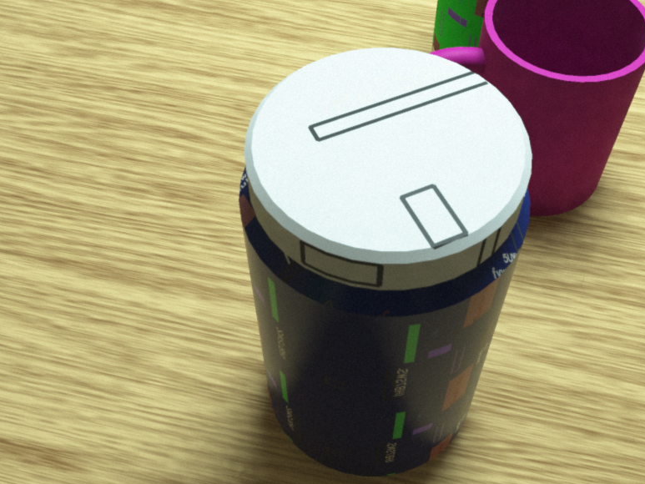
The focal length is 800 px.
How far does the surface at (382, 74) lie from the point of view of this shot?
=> 21 centimetres
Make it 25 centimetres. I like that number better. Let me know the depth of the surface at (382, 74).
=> 21 centimetres
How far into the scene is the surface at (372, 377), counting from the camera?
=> 22 centimetres
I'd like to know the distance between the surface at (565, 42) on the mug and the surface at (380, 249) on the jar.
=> 22 centimetres
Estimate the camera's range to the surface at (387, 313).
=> 19 centimetres
